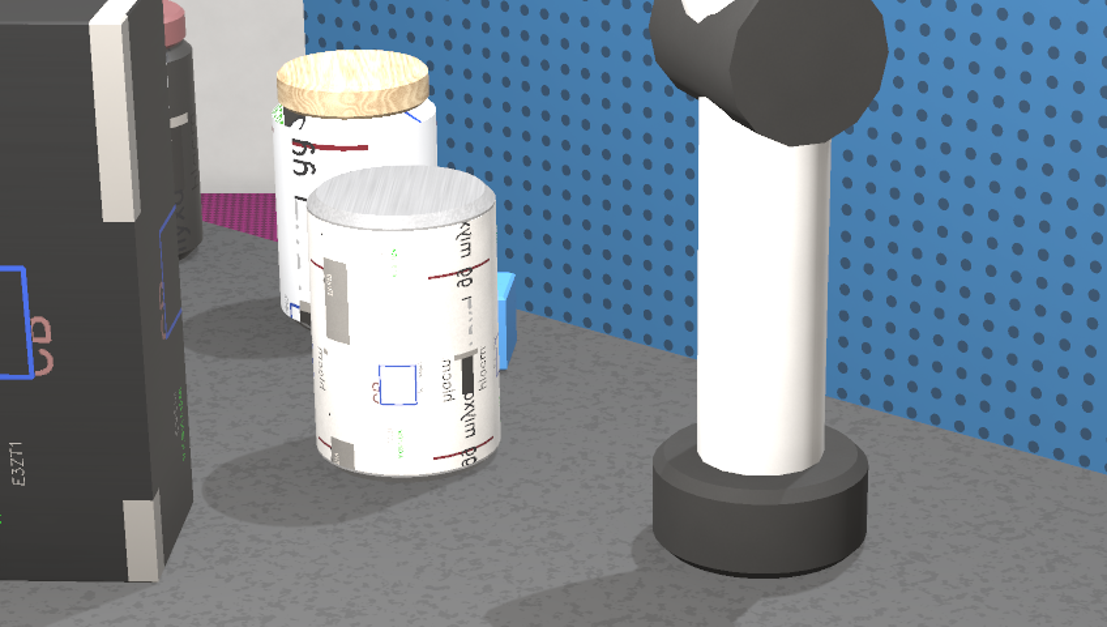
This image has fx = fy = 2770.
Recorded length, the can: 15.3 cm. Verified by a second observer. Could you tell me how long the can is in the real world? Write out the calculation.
Real size: about 15.3 cm (given)
Answer: 15.3 cm
